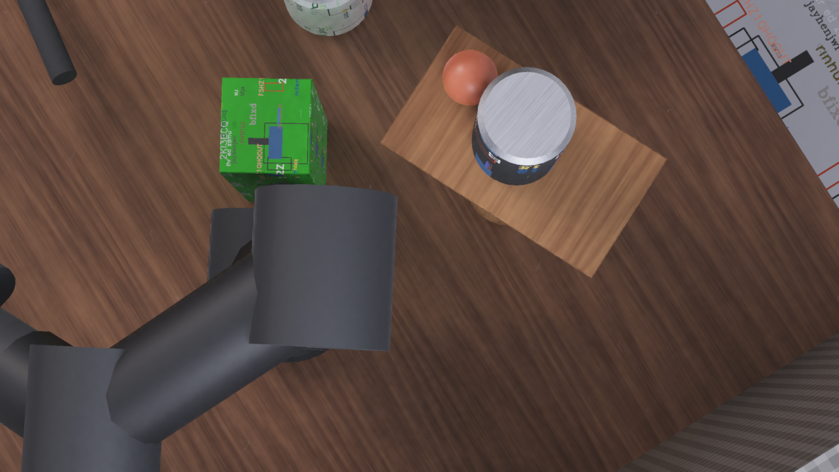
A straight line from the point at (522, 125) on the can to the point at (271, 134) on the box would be 8.8 inches long.
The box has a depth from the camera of 45.8 inches.
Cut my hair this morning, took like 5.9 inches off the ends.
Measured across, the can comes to 2.5 inches.
